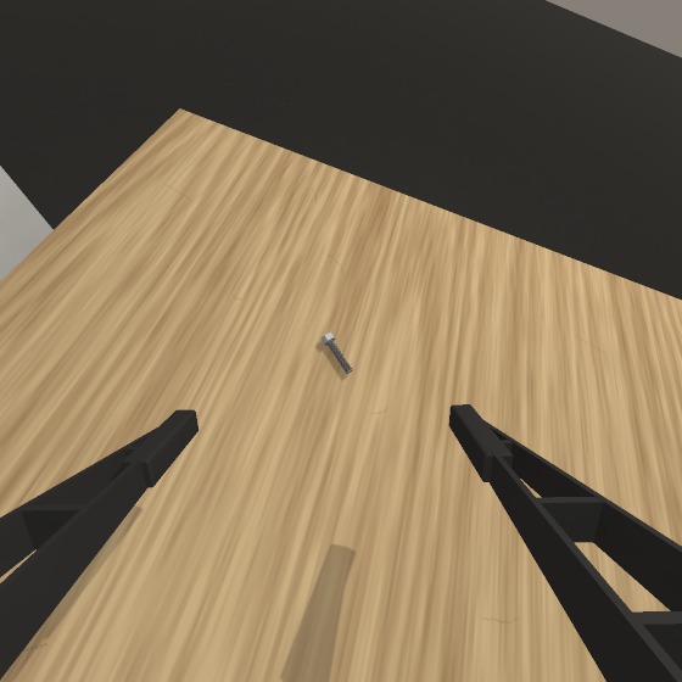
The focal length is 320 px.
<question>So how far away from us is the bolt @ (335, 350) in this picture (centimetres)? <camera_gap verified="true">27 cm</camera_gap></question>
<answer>27cm, going by the figure you gave.</answer>
